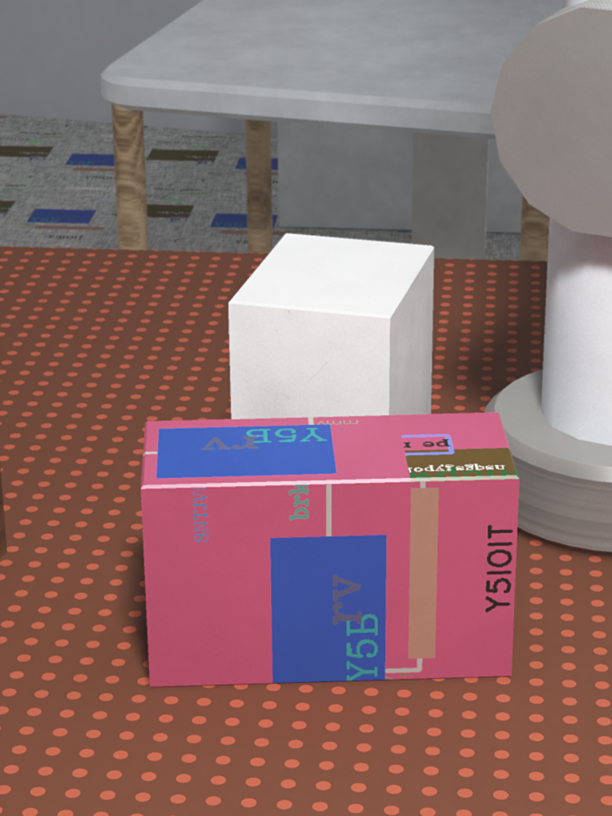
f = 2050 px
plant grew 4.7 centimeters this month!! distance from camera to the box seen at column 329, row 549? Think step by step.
Physical size ≈ 11.4 cm
Endpoints: (144, 554), (515, 544)
Size in pixels = √((515 − 144)² + (554 − 544)²) = 371 px
Distance from the camera = focal length × physical size ÷ size in pixels = 2050 × 11.4 ÷ 371 = 63.0 cm
